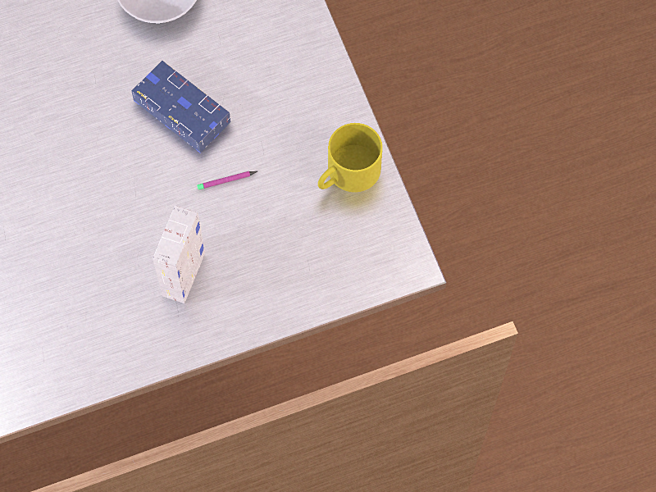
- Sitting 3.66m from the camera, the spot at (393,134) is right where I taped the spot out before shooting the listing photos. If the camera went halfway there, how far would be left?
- 1.83m
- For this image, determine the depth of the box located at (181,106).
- approximately 2.77m
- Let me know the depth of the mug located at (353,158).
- approximately 2.76m
